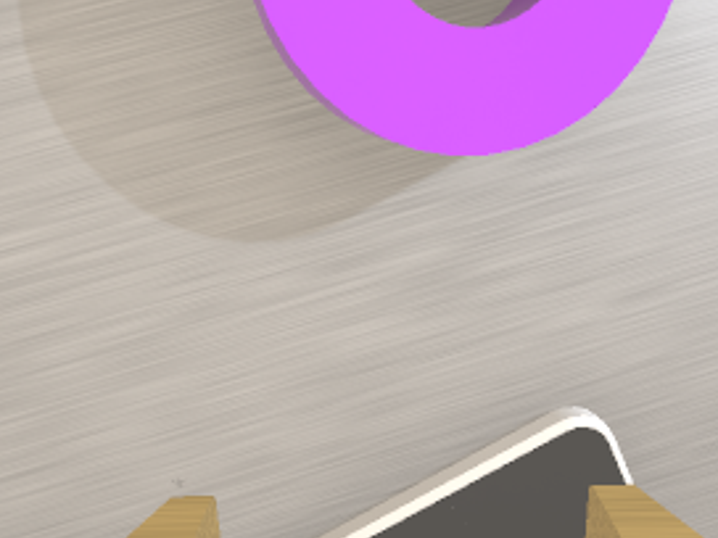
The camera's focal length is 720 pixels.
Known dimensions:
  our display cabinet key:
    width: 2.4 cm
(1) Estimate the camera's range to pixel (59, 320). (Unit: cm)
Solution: 13.8
